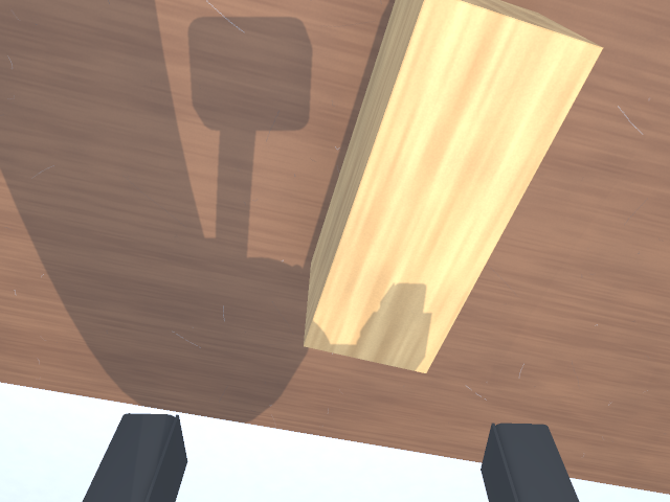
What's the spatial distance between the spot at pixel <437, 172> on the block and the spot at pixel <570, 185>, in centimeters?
11 cm

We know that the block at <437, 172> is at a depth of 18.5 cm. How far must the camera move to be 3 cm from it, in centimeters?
15.5 cm

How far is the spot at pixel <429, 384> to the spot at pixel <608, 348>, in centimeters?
11 cm

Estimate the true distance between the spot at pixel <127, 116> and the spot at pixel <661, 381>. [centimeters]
34.8 cm

